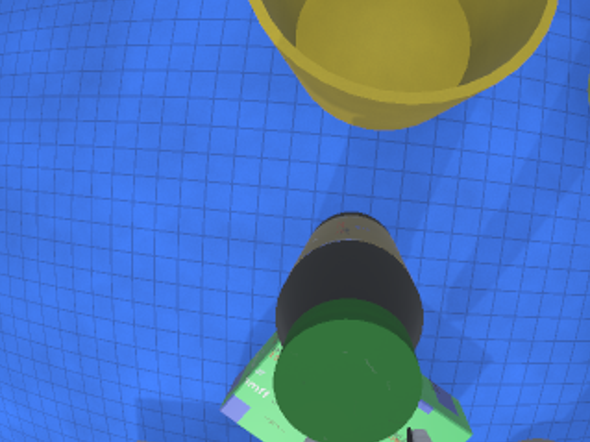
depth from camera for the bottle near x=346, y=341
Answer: 8.2 centimeters
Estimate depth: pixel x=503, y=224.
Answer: 19.6 centimeters
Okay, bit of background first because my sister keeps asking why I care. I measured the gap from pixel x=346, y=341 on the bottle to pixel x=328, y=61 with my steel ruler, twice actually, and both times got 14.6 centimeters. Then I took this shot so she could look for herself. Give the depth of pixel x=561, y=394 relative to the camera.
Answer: 20.2 centimeters
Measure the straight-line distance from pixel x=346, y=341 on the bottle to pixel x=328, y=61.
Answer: 14.6 centimeters
